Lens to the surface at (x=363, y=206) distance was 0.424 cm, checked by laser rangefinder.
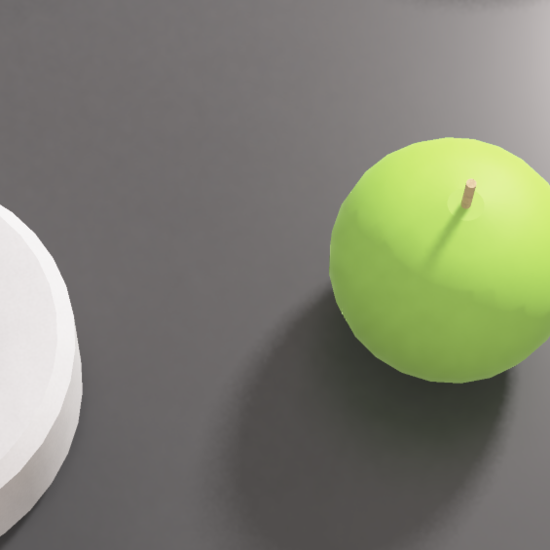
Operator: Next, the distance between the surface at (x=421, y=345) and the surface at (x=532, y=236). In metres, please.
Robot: 0.038m
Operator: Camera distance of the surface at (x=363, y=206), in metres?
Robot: Roughly 0.424m. The 0.424 cm figure must have the wrong number or unit.
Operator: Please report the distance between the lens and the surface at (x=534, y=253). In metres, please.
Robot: 0.415m
